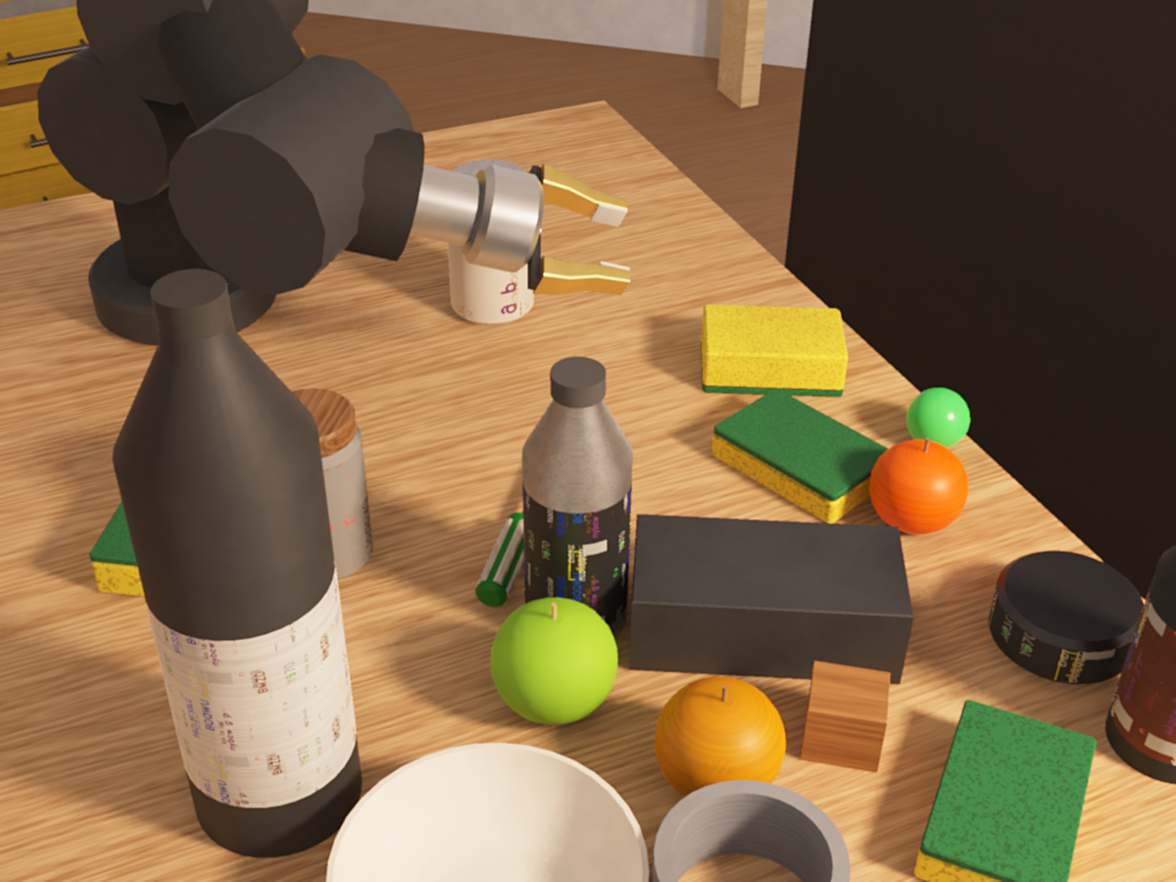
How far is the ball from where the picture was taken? Roughly 99.2 cm from the viewpoint.
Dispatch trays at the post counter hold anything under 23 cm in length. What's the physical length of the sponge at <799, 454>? Looks like 10.9 cm.
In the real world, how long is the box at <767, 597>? I'd say 15.6 cm.
